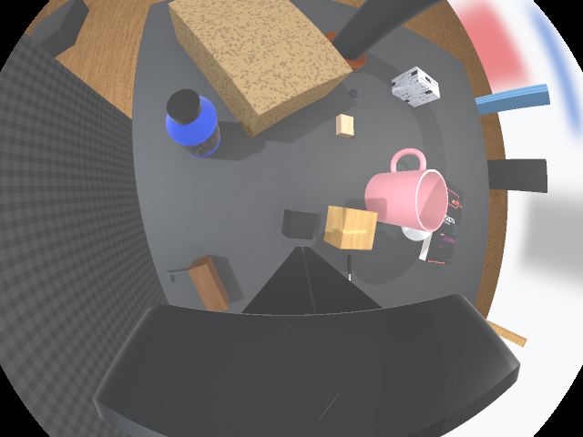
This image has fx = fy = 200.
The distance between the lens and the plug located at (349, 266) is 32.7 cm.
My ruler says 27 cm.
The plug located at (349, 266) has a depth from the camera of 27 cm.
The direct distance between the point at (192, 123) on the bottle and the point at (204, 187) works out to 9.5 cm.
